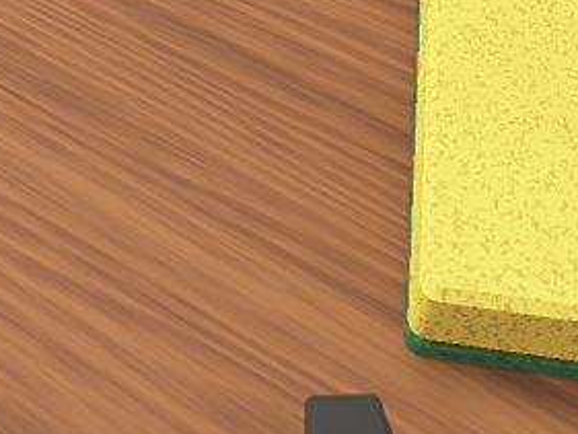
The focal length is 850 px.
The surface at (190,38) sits 220mm from the camera.
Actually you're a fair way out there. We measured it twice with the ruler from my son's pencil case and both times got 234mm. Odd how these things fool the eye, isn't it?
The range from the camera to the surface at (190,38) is 234mm.
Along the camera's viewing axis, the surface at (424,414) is 175mm out.
